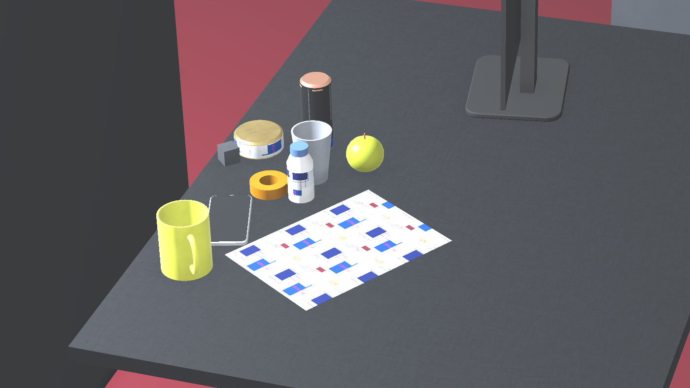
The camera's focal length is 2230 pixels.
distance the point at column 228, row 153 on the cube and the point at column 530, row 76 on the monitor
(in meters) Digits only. 0.56
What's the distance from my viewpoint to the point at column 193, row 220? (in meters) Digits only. 3.52
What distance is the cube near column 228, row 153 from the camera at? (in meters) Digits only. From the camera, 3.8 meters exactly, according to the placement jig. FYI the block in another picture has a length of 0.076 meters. 3.8
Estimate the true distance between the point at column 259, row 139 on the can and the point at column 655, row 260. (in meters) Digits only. 0.73
